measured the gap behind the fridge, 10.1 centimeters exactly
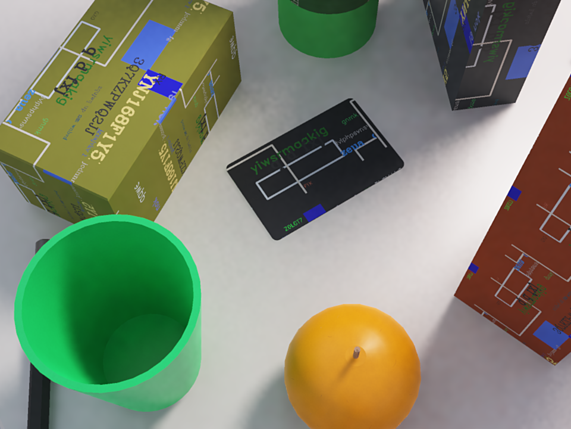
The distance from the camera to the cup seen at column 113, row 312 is 37.8 centimeters.
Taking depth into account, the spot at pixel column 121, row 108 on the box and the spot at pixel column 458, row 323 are 19.9 centimeters apart.
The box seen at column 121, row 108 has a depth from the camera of 37.6 centimeters.
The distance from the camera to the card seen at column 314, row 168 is 43 centimeters.
